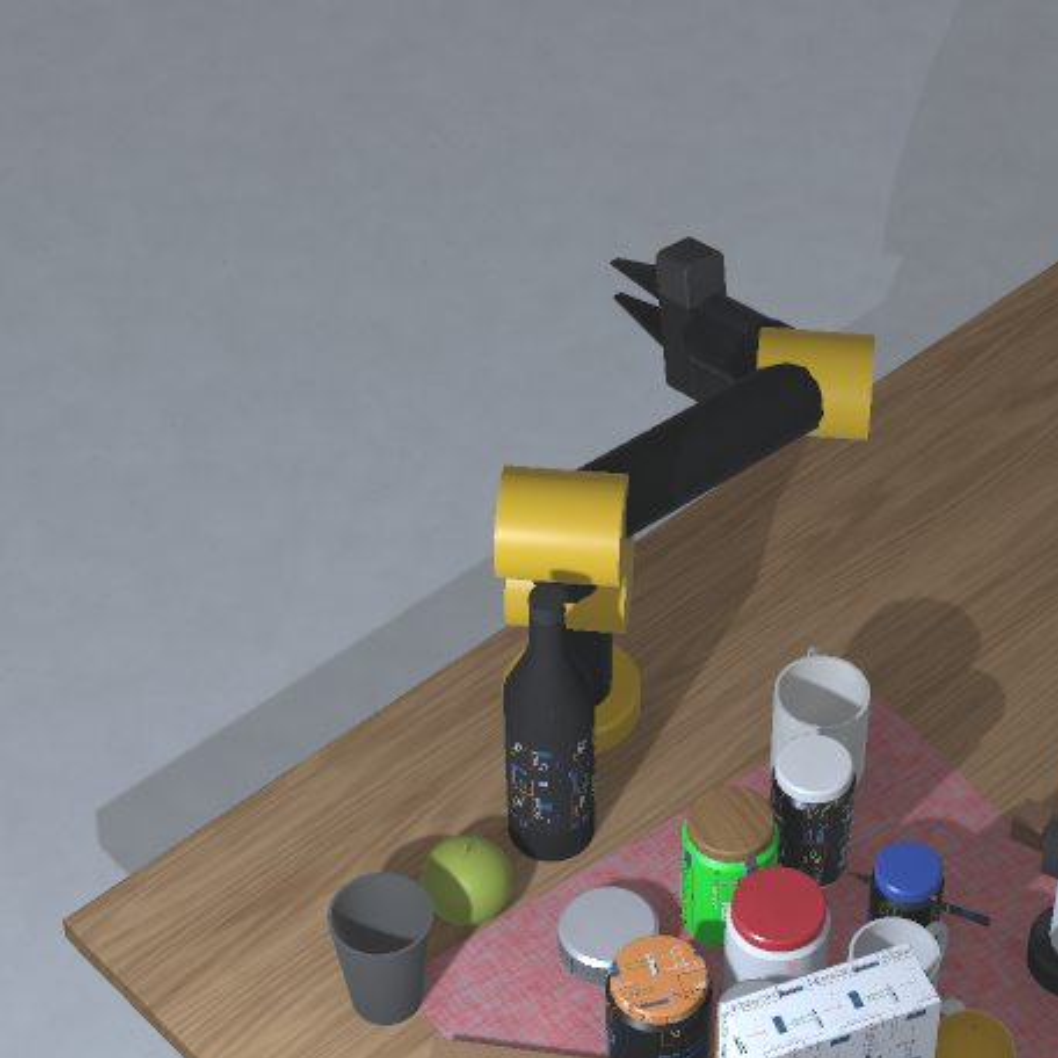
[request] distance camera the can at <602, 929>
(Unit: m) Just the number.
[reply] 2.75
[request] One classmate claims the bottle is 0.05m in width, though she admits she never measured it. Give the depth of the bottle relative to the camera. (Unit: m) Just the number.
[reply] 2.72
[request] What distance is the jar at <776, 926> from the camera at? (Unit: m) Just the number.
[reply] 2.63
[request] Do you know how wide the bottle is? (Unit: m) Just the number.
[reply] 0.07
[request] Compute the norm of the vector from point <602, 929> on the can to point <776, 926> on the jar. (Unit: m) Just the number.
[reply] 0.19
